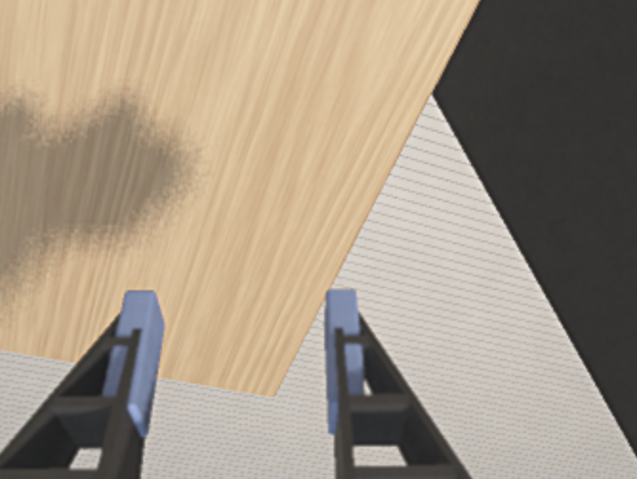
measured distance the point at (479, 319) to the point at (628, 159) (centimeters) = 95.9
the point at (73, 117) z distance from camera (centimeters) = 25.4
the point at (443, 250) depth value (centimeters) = 132.8
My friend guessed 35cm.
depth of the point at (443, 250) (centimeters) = 132.8
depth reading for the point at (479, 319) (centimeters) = 146.8
